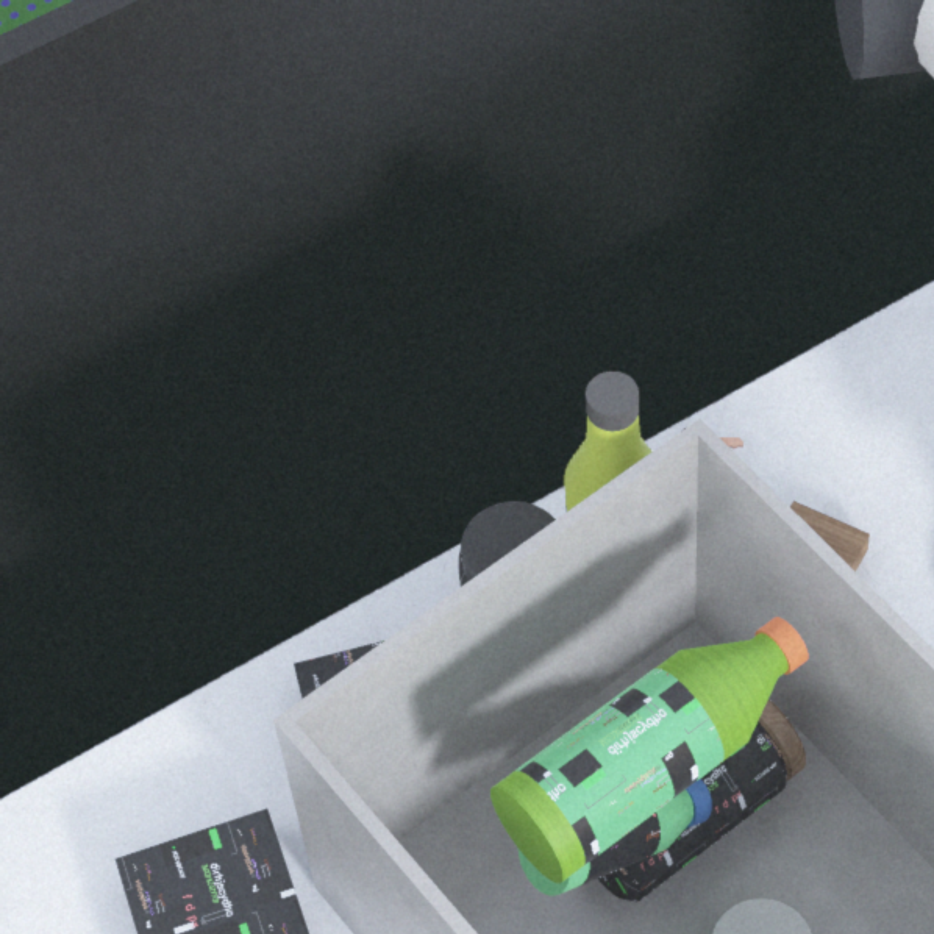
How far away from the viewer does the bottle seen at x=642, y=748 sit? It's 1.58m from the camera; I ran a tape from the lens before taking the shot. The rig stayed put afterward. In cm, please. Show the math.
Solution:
Depth = 158.0 cm (your figure)
There's nothing to calculate: the depth is 158.0 cm.
